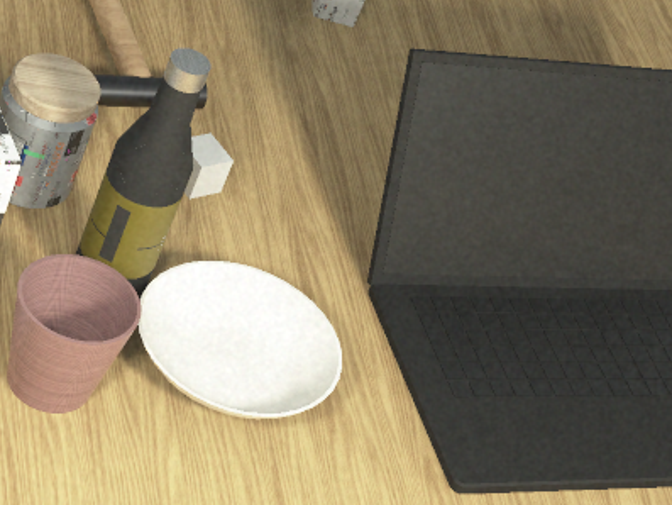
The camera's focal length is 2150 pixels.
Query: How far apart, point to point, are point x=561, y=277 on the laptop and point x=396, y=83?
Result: Somewhere around 0.28 meters.
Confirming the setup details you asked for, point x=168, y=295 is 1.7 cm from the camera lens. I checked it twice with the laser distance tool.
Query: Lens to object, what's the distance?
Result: I think there's been a mix-up: it looks like 1.68 meters, not 1.7 cm.
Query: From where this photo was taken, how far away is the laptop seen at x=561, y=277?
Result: Around 1.86 meters.
